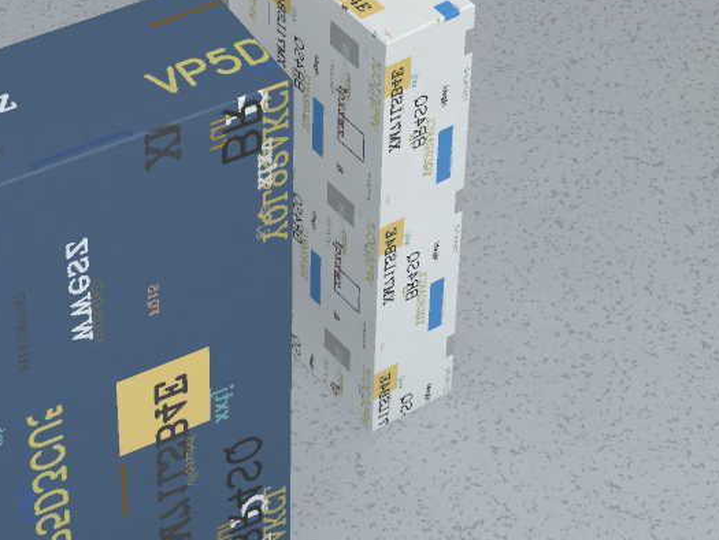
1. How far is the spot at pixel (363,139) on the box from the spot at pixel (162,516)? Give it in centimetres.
14.9 centimeters.
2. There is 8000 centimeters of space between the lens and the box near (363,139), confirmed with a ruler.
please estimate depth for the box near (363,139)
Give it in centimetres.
8000 centimeters can't be right. It looks like about 100.6 centimeters.
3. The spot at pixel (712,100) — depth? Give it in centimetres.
124.4 centimeters.
